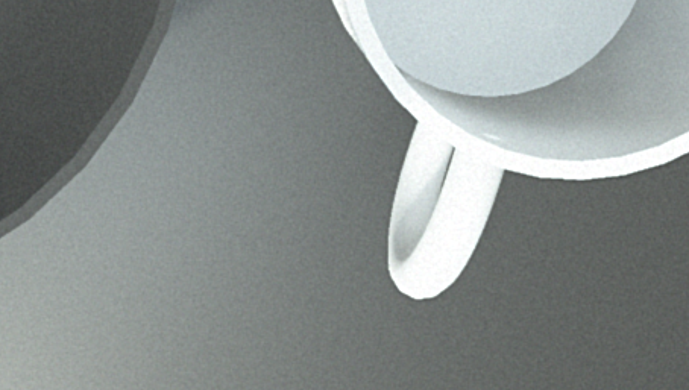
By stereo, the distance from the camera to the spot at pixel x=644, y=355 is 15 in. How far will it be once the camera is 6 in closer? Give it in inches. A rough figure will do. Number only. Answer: 9
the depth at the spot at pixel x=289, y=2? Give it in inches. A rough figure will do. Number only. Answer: 14
